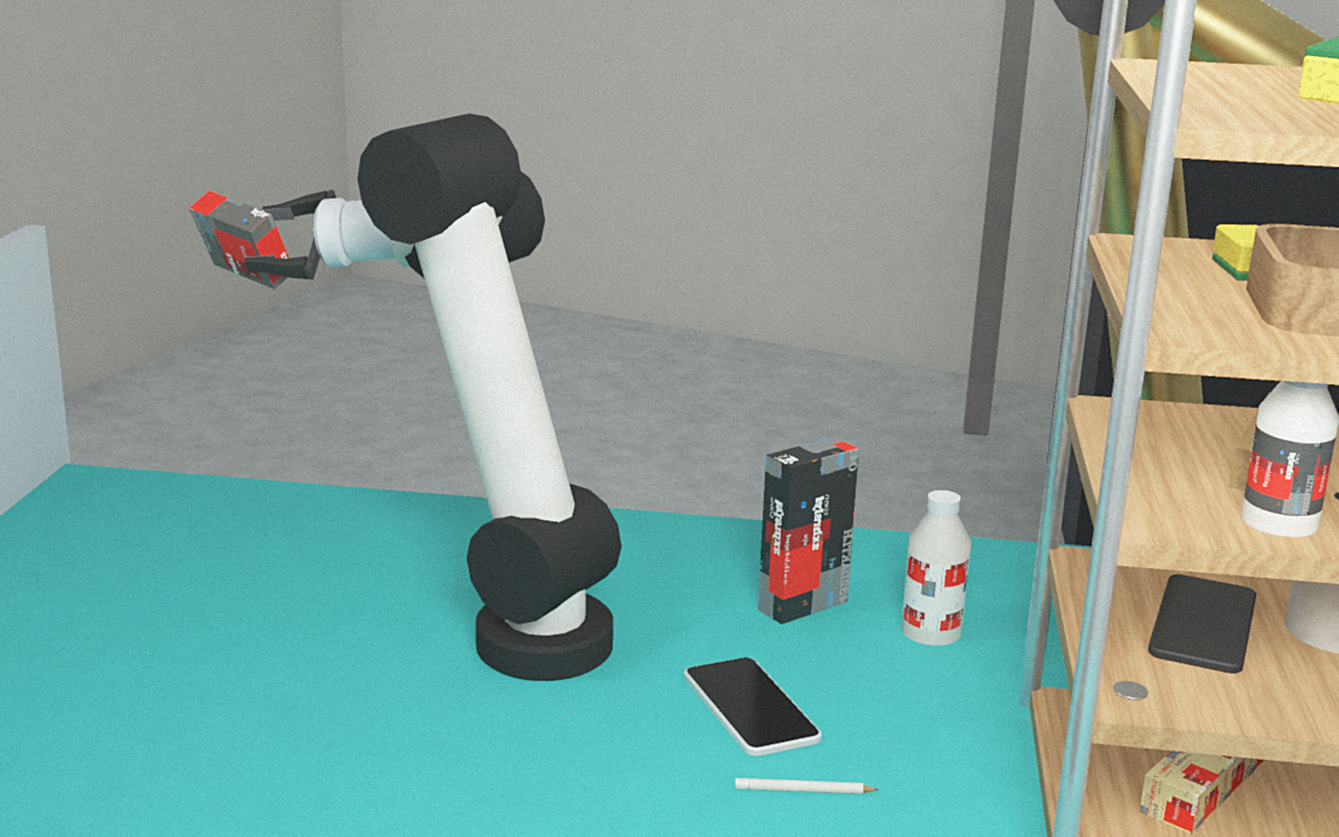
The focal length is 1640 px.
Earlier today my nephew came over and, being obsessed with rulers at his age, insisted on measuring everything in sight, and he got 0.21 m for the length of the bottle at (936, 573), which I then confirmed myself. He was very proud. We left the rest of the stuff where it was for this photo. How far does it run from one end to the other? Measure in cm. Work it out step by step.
Actual size = 21.0 cm, as given
So the length is 21.0 cm.
